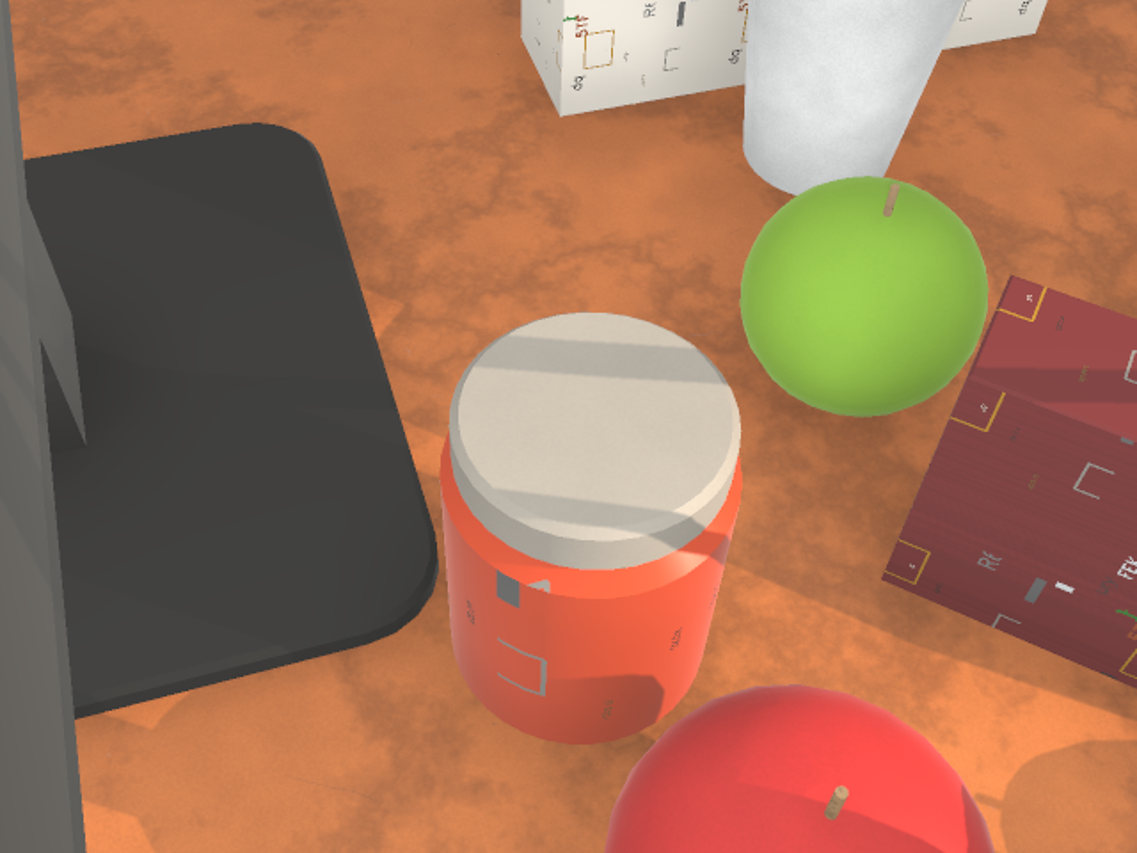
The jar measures 2.5 inches across.
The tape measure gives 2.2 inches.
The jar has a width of 2.2 inches.
